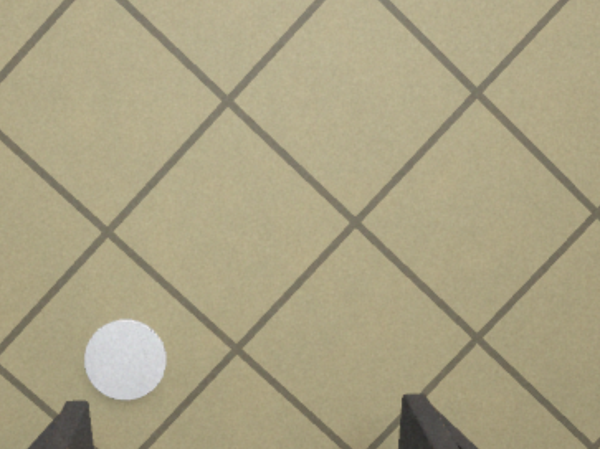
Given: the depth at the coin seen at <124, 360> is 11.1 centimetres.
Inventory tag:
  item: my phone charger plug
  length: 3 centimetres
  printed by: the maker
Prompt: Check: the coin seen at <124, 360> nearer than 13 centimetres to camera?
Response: yep

